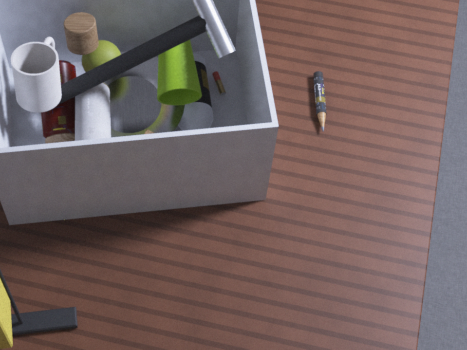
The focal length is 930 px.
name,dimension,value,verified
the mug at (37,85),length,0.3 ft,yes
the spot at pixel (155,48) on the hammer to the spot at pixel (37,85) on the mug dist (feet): 0.5
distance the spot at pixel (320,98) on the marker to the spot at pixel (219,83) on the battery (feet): 0.5
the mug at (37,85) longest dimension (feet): 0.3
